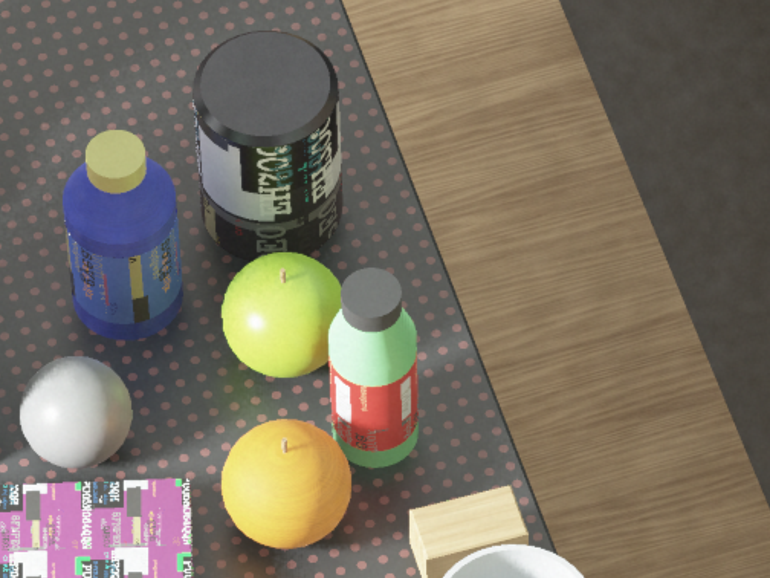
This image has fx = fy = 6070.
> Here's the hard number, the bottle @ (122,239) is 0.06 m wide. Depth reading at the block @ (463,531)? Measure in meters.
3.22 meters
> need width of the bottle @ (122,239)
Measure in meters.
0.06 meters
